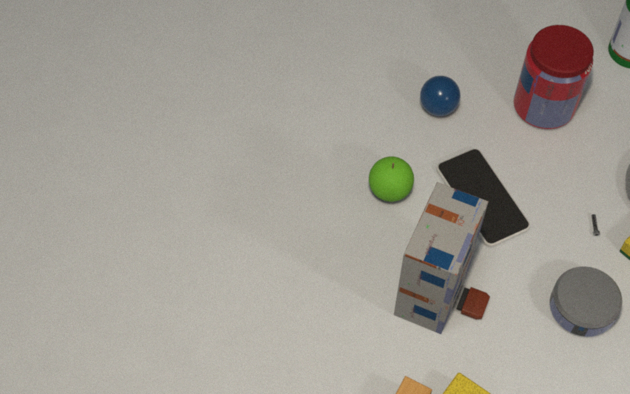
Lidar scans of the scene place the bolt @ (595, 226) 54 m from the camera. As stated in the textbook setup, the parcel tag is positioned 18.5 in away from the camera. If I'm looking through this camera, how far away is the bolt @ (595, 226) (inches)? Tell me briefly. Roughly 53.9 in. The 54 m figure must have the wrong number or unit.
